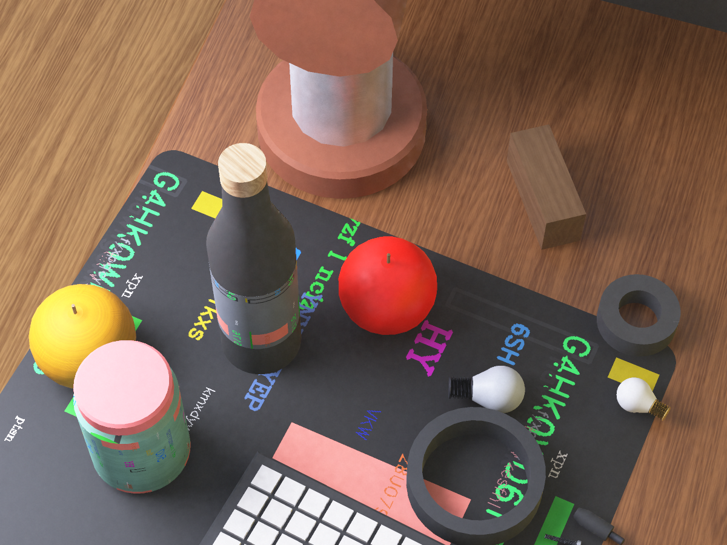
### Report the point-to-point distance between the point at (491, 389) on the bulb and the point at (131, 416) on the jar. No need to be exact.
26 centimeters

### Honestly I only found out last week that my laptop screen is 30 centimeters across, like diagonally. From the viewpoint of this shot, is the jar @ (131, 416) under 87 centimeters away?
no

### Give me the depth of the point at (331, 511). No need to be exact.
111 centimeters

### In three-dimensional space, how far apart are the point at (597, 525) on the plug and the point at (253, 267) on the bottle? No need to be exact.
30 centimeters

